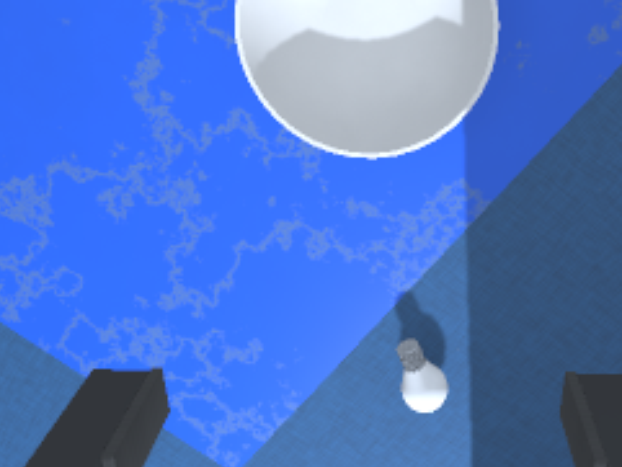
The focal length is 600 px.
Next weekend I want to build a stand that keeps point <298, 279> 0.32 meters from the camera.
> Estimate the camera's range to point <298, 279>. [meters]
0.453 meters
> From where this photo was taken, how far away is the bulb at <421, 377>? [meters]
0.436 meters
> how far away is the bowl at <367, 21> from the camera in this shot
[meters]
0.362 meters
